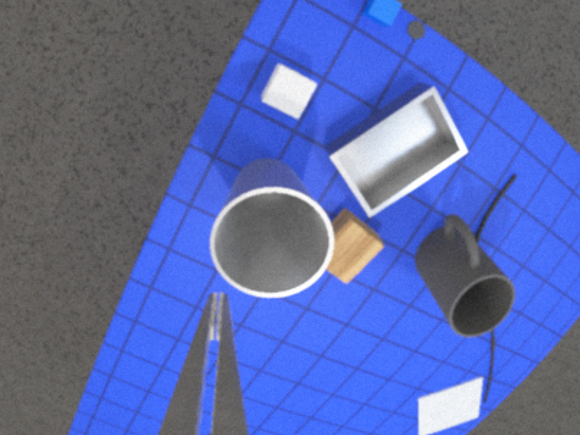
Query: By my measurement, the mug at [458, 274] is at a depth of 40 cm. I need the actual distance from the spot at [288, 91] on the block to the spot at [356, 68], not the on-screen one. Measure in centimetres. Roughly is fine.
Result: 8 cm
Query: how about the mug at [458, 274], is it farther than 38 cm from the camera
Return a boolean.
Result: True
